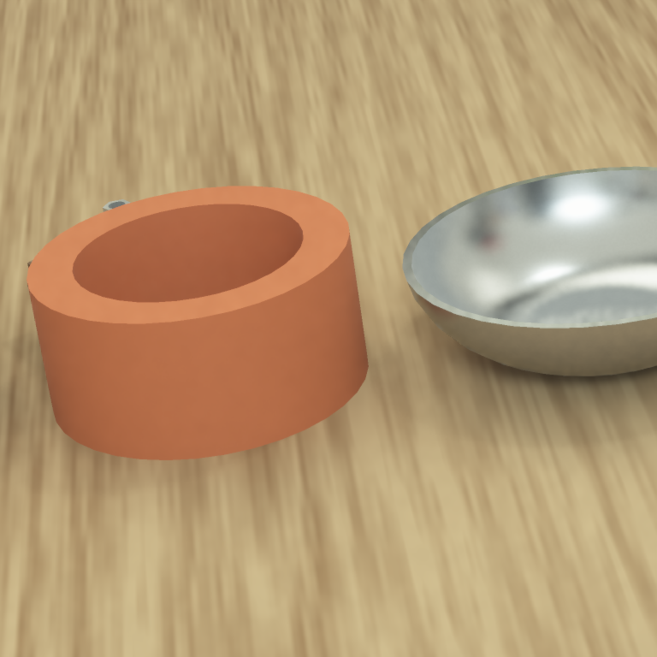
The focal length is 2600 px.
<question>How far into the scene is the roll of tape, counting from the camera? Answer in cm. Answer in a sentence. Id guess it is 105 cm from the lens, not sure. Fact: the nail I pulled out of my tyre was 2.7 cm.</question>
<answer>It's about 80 cm away.</answer>
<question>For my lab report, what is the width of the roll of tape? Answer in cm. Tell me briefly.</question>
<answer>Something like 10.3 cm.</answer>
